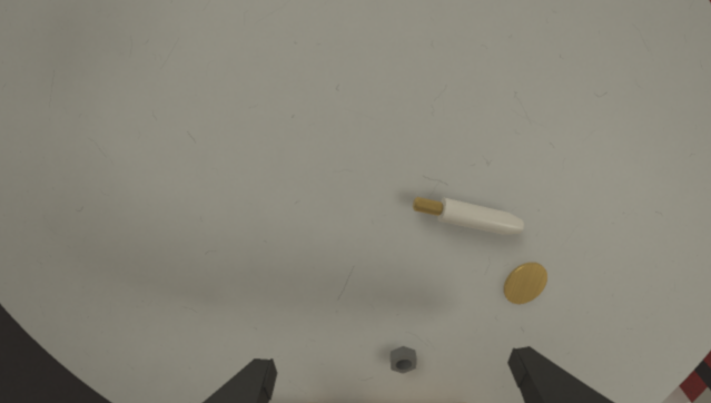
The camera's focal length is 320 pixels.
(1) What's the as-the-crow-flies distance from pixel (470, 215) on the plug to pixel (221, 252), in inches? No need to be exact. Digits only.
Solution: 4
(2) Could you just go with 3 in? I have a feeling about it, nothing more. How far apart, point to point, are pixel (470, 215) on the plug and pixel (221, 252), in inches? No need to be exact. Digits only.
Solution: 4
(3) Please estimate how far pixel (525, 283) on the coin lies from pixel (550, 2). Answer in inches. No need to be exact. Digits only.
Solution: 5
